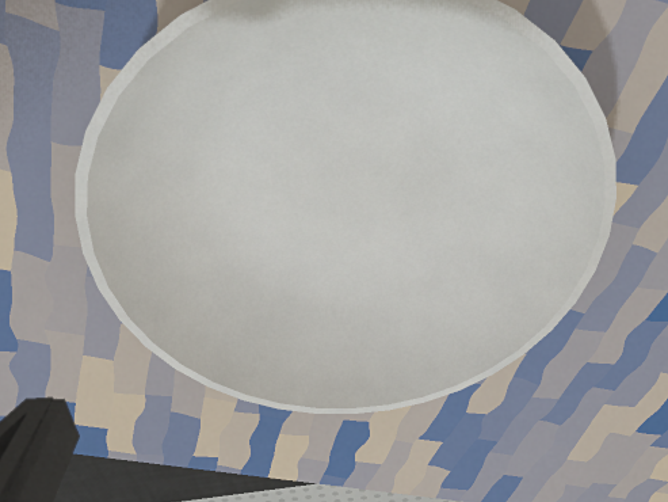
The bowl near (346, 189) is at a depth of 19.6cm.
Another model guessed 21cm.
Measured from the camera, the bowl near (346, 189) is 19.6cm away.
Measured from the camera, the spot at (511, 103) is 16.8cm away.
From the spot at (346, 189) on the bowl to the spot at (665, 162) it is 10.5cm.
